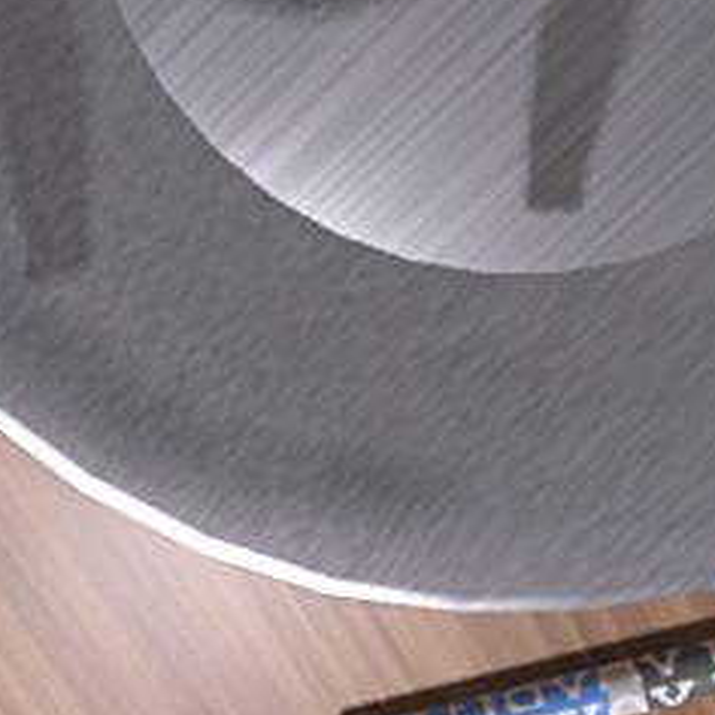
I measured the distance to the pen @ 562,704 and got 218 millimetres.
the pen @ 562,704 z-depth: 218 millimetres.
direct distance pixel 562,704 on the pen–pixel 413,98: 95 millimetres.
